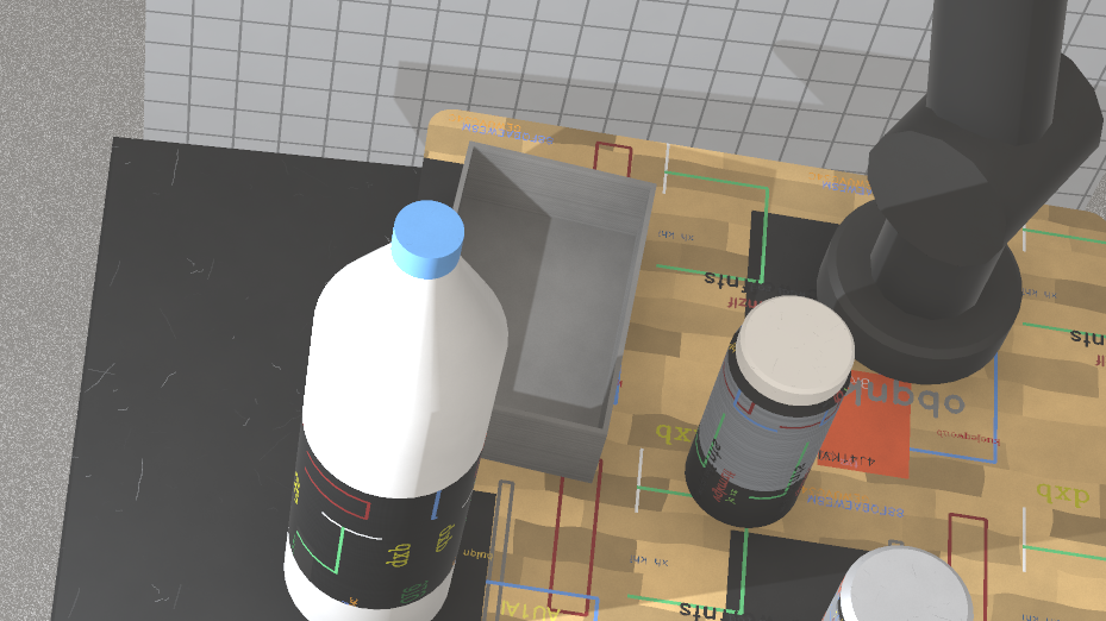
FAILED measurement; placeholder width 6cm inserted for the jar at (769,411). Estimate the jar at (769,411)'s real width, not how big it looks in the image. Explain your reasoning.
Distance ≈ 134.2 cm
Endpoints: (714, 387), (825, 436)
Size in pixels = √((825 − 714)² + (436 − 387)²) = 121 px
Focal length ≈ 2630 px
Actual size = distance × size in pixels ÷ focal length = 134.2 × 121 ÷ 2630 = 6.2 cm
